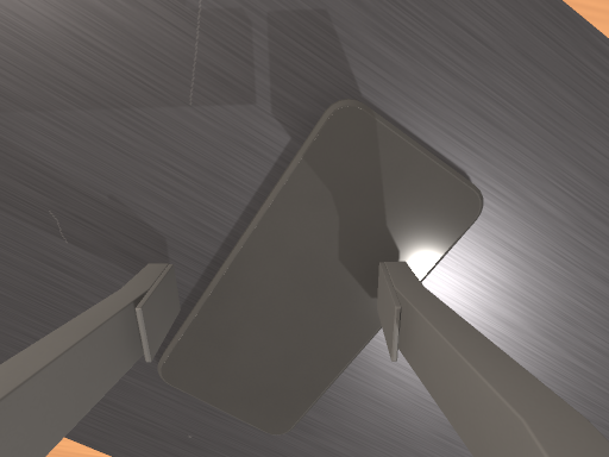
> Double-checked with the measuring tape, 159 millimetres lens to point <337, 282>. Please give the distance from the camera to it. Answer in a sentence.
Point <337, 282> sits 159 millimetres from the camera.
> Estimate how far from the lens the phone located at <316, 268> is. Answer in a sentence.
Seen from the camera, the phone located at <316, 268> lies at a depth of 157 millimetres.
